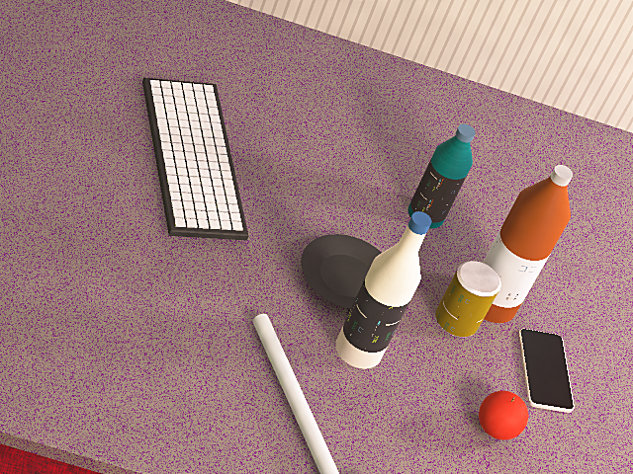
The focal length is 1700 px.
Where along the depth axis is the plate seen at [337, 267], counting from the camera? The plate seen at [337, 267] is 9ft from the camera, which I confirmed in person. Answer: 9ft
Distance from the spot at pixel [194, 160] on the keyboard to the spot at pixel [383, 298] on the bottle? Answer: about 1.6ft
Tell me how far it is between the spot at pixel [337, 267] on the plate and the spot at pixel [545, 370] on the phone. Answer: about 1.2ft
